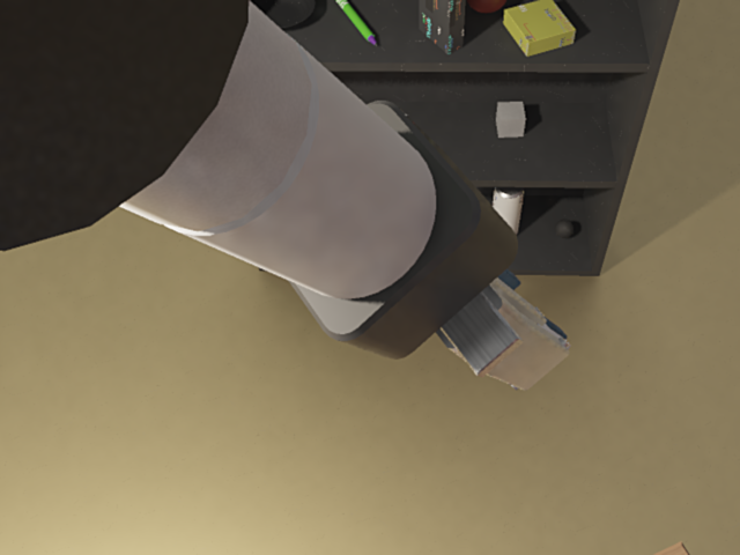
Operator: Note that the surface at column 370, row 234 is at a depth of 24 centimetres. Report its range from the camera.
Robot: 24 centimetres
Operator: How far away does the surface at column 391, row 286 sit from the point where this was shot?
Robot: 27.2 centimetres
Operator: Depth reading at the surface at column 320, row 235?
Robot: 22.6 centimetres
